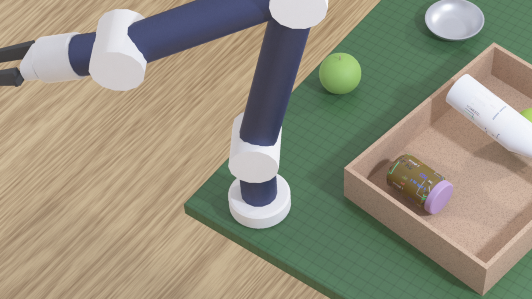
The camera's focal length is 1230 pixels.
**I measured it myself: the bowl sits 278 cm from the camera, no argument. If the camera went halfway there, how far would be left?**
139 cm

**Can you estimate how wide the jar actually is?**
about 8 cm

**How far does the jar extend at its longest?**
about 13 cm

